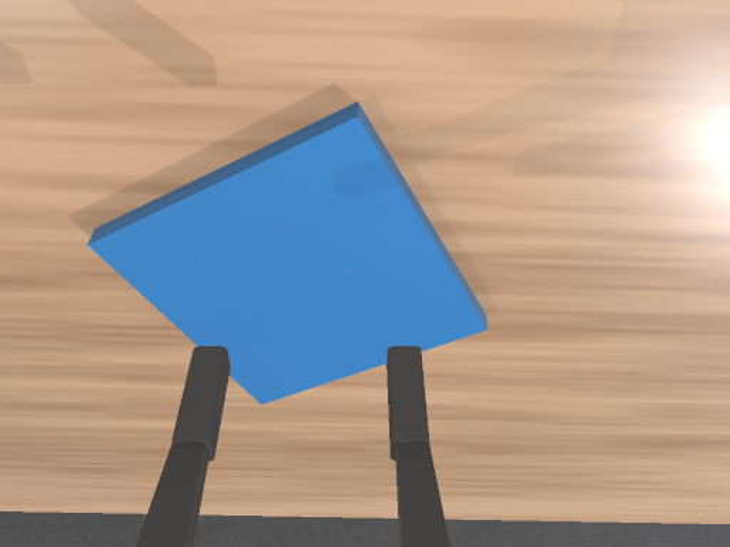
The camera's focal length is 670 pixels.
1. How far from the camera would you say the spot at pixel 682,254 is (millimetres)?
187 mm.
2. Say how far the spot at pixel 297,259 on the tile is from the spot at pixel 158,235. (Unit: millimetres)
36 mm.
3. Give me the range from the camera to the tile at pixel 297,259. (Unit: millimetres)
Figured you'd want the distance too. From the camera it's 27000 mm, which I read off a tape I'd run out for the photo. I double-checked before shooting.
Roughly 180 mm. The 27000 mm figure must have the wrong number or unit.
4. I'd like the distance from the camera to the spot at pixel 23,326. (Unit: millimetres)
209 mm.
